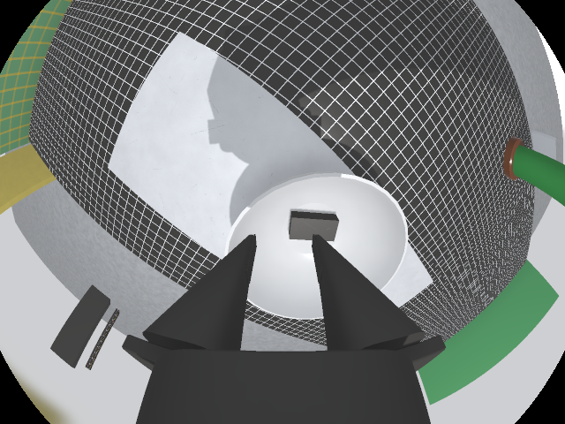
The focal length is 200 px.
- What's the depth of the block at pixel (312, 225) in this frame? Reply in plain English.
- About 0.225 meters.
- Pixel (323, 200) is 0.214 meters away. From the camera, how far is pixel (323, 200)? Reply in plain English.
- You said it's 0.214 meters.
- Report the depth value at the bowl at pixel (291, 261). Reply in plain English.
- 0.249 meters.
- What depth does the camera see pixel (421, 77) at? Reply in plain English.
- It's 0.148 meters away.
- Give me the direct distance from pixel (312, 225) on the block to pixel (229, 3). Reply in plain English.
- 0.266 meters
